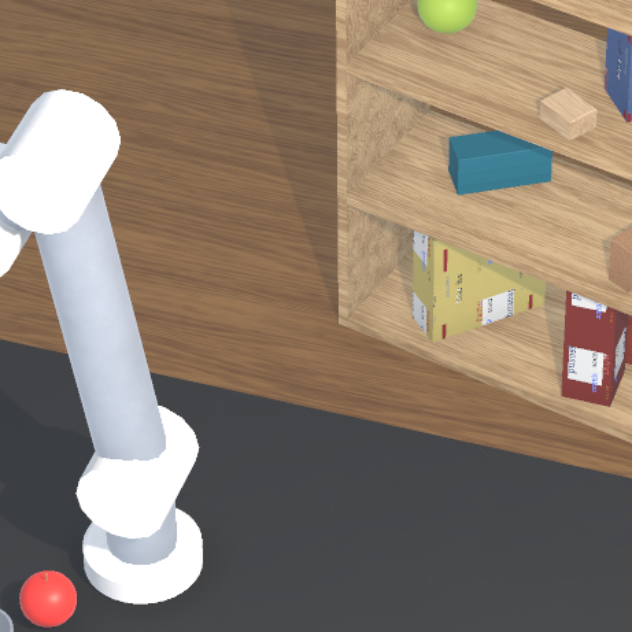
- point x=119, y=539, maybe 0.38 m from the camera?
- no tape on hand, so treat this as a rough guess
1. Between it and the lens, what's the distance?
3.88 m
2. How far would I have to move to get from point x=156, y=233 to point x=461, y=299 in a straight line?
0.5 m
